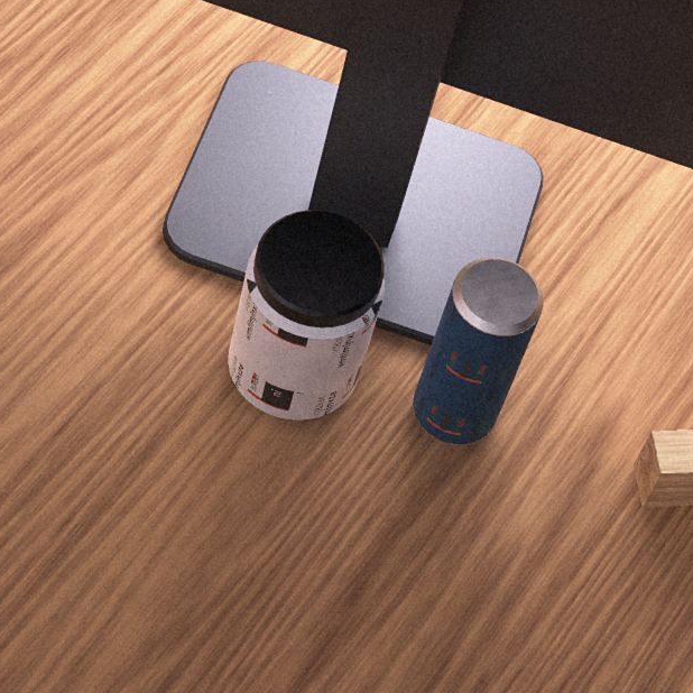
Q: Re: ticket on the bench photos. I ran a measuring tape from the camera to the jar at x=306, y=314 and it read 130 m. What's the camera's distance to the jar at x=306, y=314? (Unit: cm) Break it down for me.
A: 130 m can't be right, so I'll go by the picture.
True span ≈ 7.8 cm
Edge pixels: (240, 298), (373, 331)
Apparent span = √((373 - 240)² + (331 - 298)²) = 137 px
Focal length ≈ 2250 px
Depth = focal length · true span / apparent span = 2250 · 7.8 / 137 = 128.1 cm
